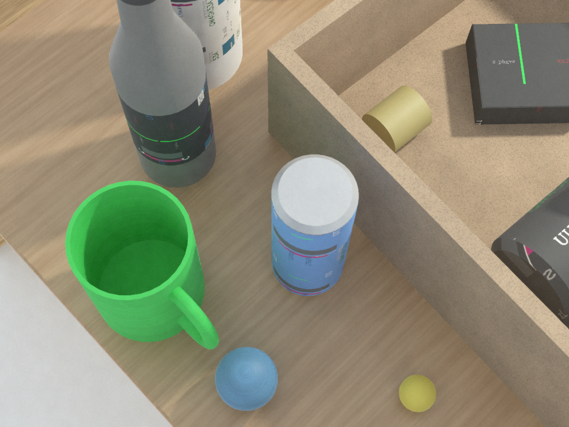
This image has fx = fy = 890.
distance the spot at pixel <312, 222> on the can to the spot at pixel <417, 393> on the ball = 15.4 centimetres.
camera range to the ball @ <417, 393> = 60.1 centimetres.
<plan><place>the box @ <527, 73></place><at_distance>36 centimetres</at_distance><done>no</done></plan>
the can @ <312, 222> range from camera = 52.9 centimetres.
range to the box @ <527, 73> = 68.9 centimetres.
